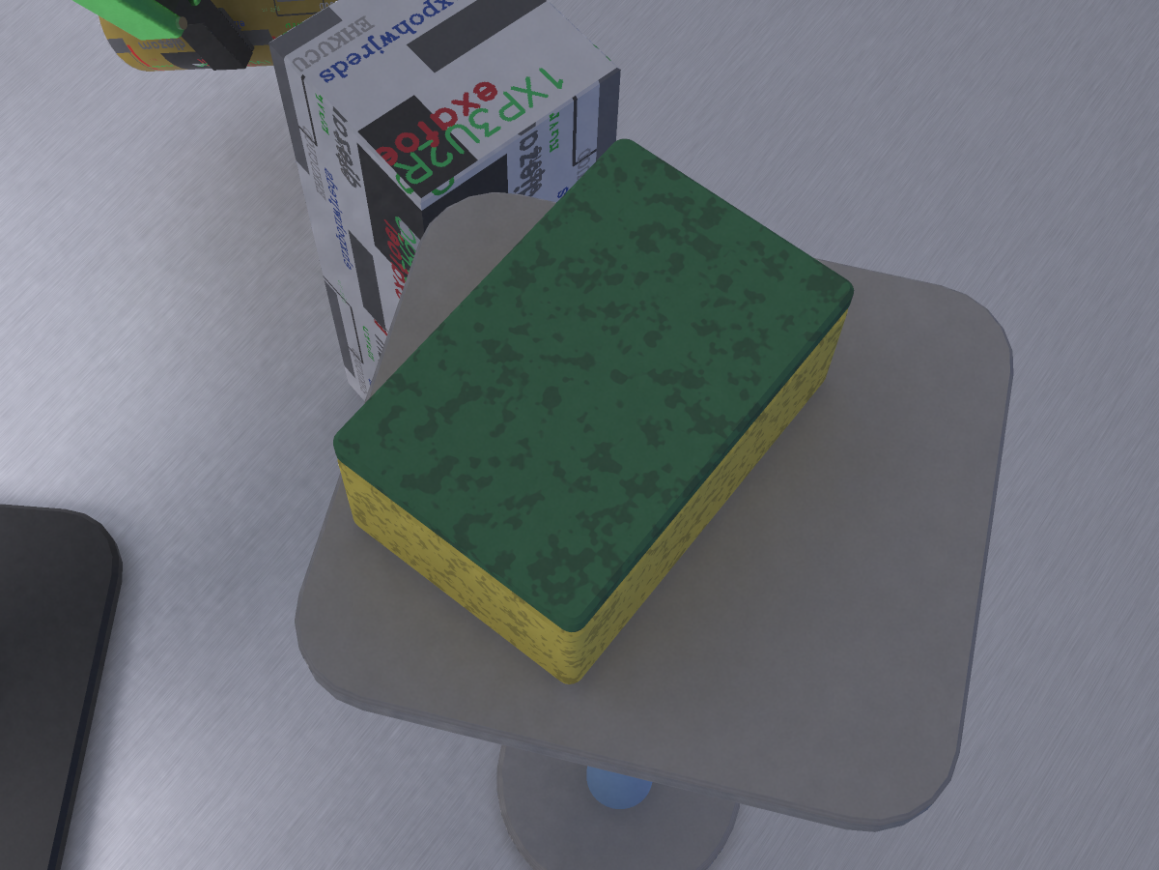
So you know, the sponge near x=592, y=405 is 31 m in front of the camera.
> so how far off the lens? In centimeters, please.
That 31 m doesn't fit this picture. I'd estimate 30.6 centimeters.
